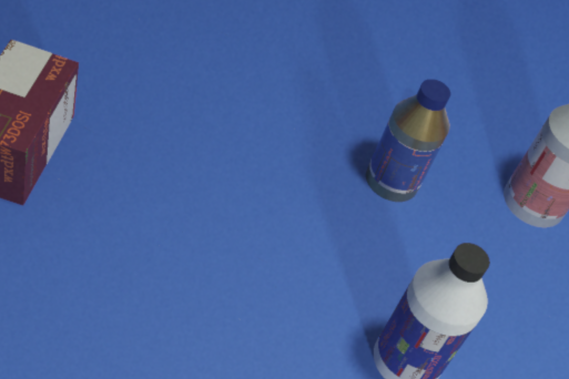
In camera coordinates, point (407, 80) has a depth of 115.1 cm.
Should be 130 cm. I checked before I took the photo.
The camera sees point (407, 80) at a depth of 130 cm.
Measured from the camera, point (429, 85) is 106.6 cm away.
